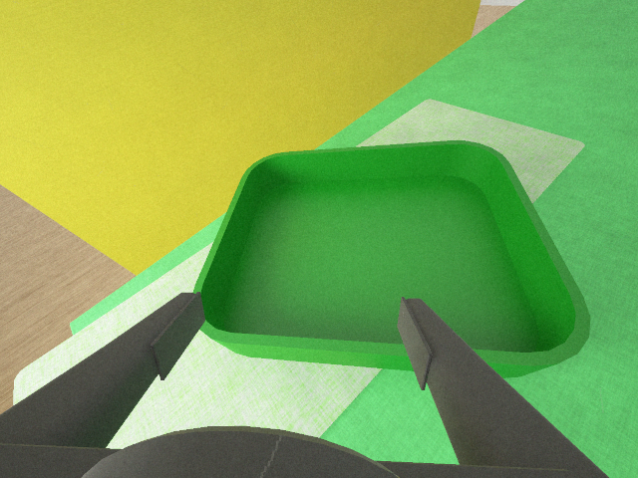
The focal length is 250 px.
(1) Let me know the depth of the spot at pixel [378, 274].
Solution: Maybe 25 centimeters.
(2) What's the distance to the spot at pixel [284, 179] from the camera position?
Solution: Its depth is about 35.1 centimeters.
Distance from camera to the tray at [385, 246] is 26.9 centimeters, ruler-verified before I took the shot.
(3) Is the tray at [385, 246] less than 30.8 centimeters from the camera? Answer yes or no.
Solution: Yes.
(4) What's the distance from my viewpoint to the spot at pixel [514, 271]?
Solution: 23.2 centimeters.
